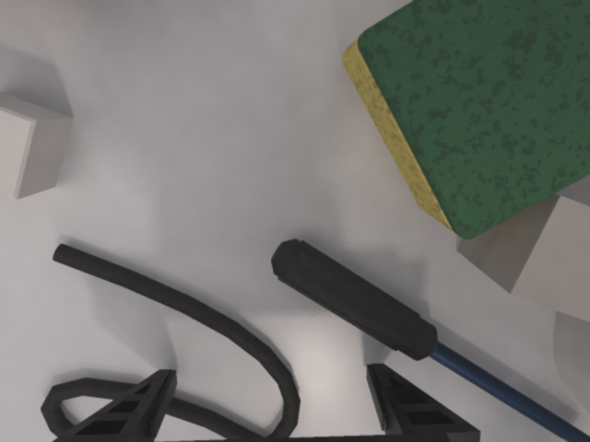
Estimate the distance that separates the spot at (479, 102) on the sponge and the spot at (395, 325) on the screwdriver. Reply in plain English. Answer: About 7.2 cm.
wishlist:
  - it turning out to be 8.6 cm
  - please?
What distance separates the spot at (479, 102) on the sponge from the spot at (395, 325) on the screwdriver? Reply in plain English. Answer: roughly 7.2 cm
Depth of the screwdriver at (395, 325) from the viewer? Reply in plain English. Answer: Estimated at 14.1 cm.
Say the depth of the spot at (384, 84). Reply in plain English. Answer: Close to 10.1 cm.
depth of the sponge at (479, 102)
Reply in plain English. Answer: 10.3 cm from the camera.
